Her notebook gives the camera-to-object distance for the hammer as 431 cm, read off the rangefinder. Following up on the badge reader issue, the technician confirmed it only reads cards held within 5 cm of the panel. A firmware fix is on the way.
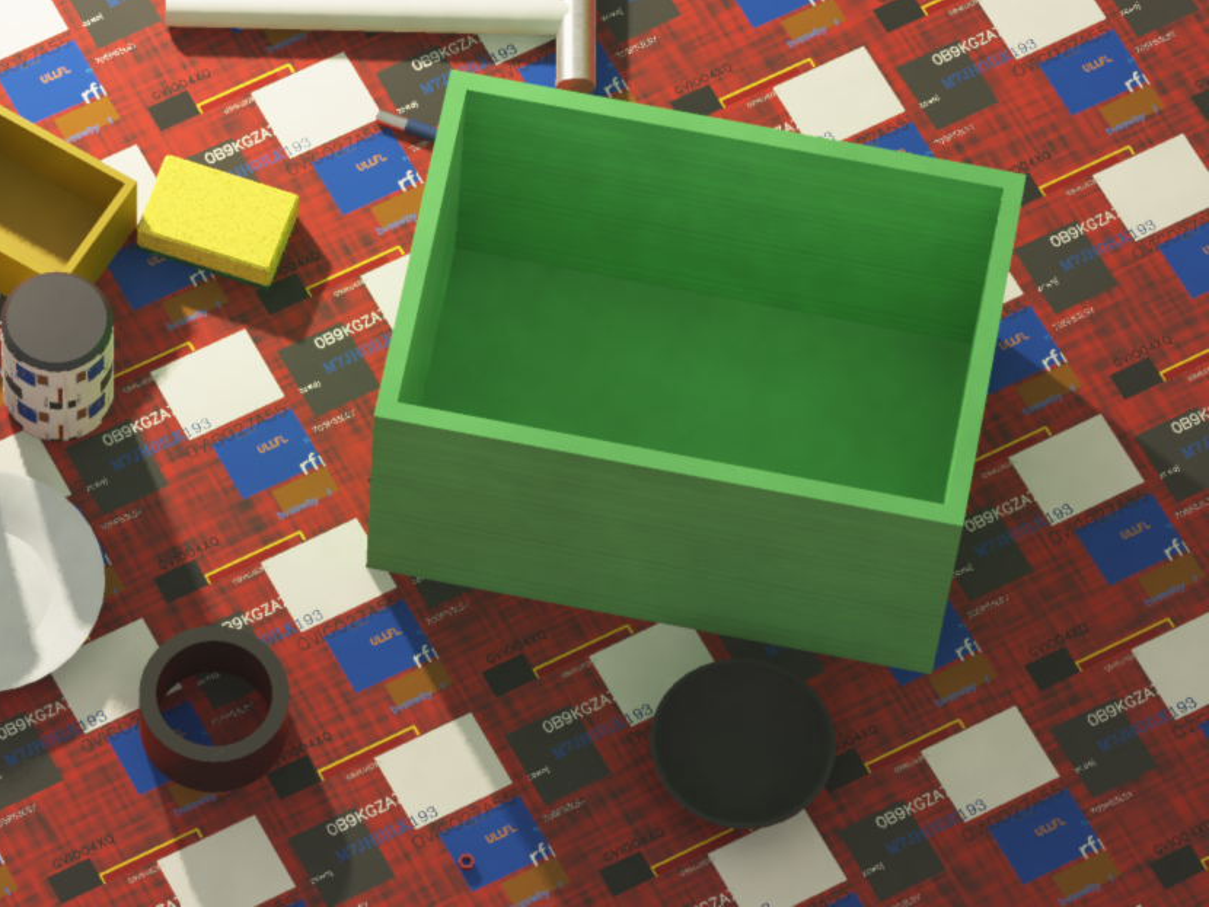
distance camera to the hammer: 431 cm
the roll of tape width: 8 cm
